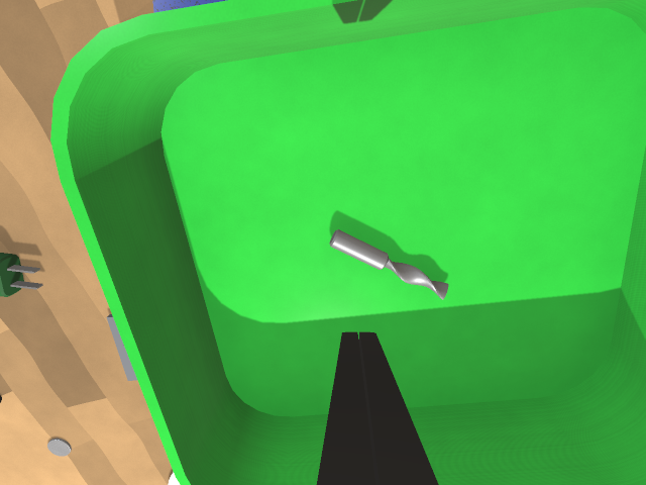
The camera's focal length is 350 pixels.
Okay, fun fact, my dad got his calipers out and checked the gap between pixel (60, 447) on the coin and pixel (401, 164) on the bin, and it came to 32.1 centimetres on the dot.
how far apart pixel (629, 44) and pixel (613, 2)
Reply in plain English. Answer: A straight line from pixel (629, 44) to pixel (613, 2) would be 2.4 centimetres long.
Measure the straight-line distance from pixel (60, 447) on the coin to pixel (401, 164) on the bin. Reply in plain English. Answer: The distance from pixel (60, 447) on the coin to pixel (401, 164) on the bin is 32.1 centimetres.
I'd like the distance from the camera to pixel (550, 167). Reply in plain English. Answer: The z-distance from the camera to pixel (550, 167) is 18.4 centimetres.
